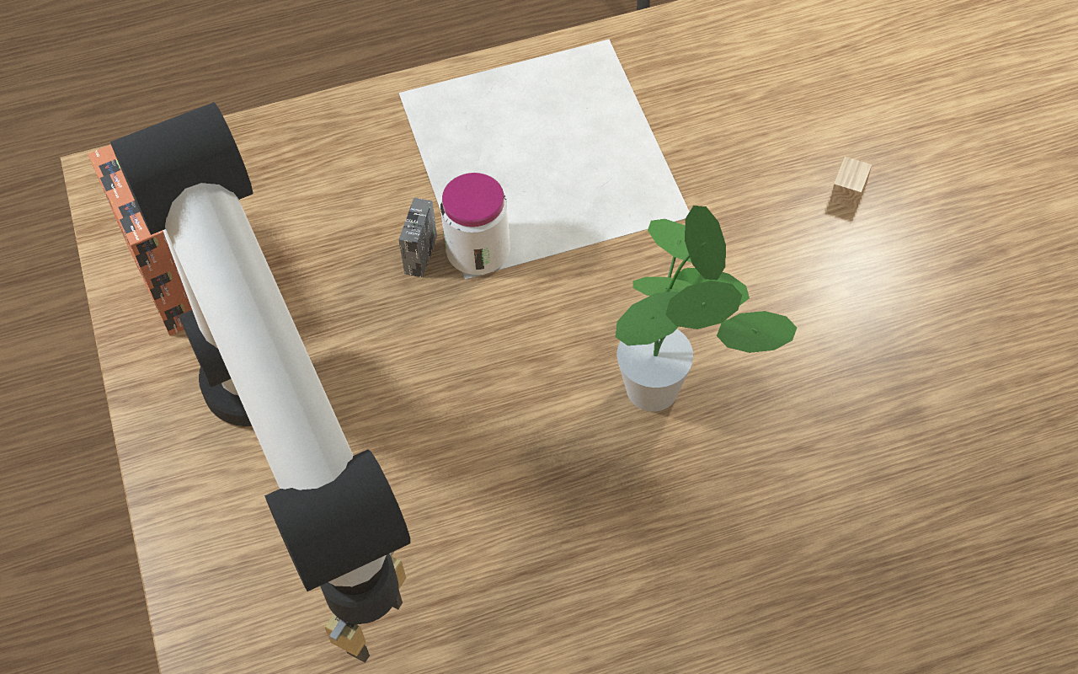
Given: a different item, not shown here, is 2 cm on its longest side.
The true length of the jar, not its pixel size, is 14 cm.
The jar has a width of 8 cm.
